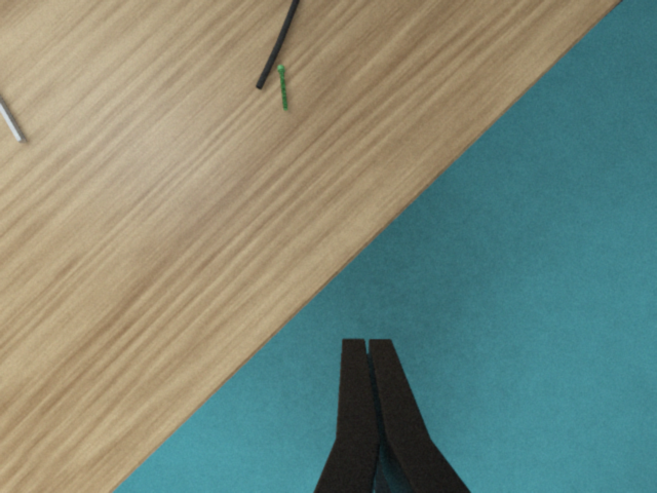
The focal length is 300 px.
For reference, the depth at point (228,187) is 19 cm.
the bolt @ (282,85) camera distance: 19 cm
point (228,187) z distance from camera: 19 cm
